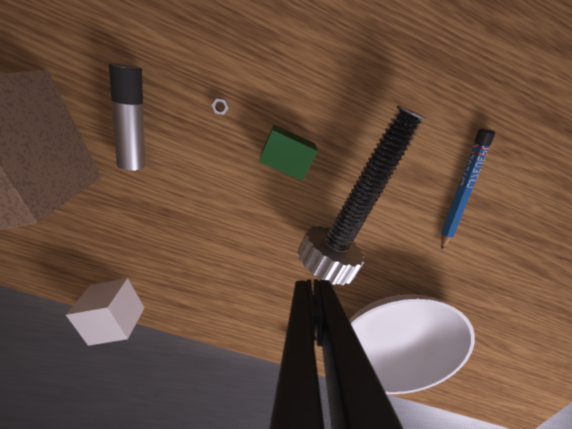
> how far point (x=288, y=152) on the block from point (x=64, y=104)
approximately 0.153 m
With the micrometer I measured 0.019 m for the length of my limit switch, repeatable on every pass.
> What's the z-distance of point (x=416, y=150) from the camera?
approximately 0.23 m
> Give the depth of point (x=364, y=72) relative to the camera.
approximately 0.206 m
